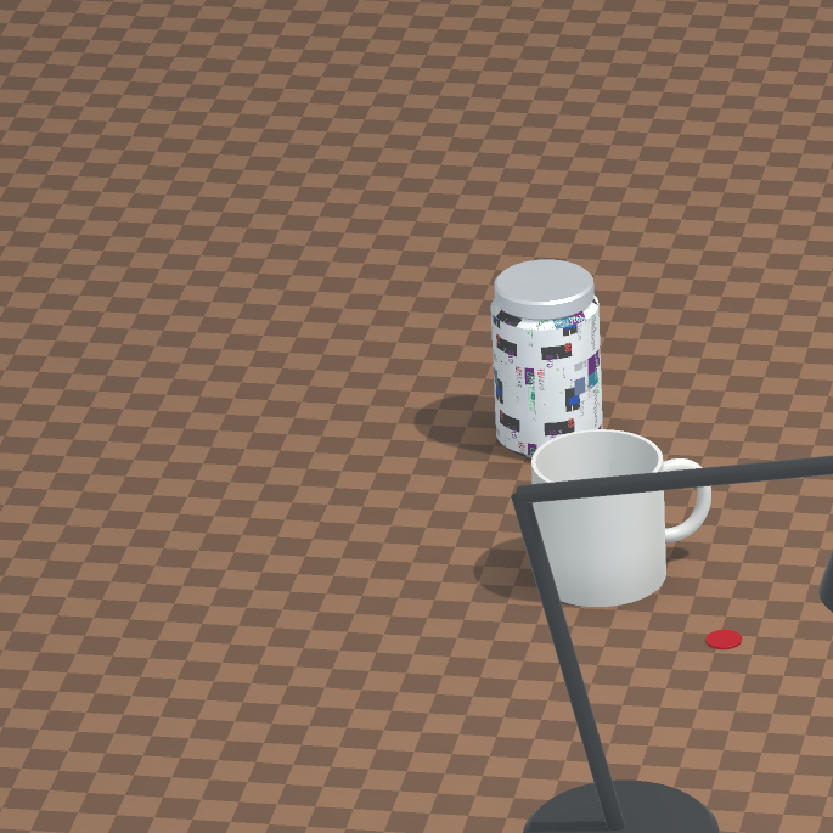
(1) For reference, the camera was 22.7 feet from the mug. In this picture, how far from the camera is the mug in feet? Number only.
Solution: 22.7
